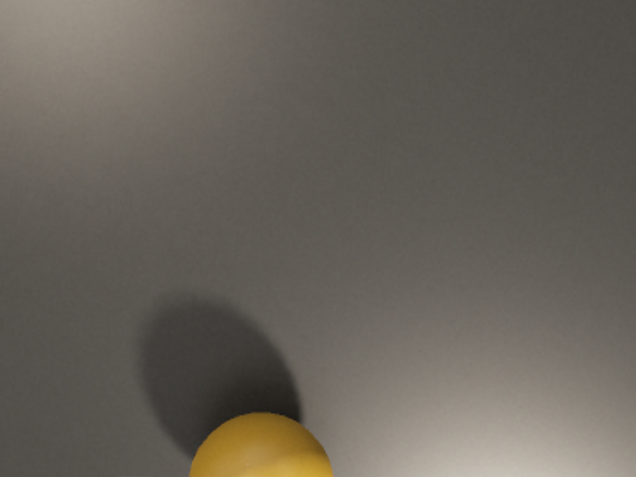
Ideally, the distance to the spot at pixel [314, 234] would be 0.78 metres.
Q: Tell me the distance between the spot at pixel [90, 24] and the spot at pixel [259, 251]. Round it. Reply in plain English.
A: Straight-line distance, the spot at pixel [90, 24] to the spot at pixel [259, 251]: 0.08 metres.
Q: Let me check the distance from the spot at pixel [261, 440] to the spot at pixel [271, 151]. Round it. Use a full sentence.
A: The vector from the spot at pixel [261, 440] to the spot at pixel [271, 151] has a length of 0.08 metres.
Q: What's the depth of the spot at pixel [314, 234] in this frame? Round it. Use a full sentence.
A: Along the camera's viewing axis, the spot at pixel [314, 234] is 0.24 metres out.
